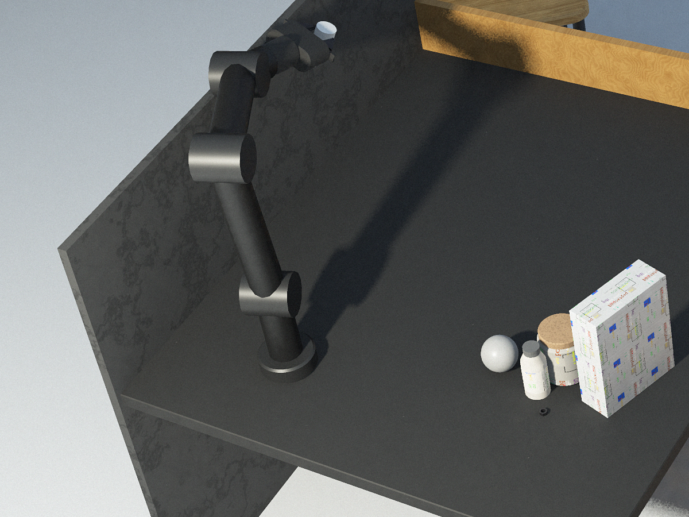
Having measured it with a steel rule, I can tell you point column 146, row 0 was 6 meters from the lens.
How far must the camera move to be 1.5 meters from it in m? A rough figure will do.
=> 4.5
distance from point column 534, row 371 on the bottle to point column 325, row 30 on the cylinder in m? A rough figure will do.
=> 0.8
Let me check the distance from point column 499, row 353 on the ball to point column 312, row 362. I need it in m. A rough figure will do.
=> 0.4
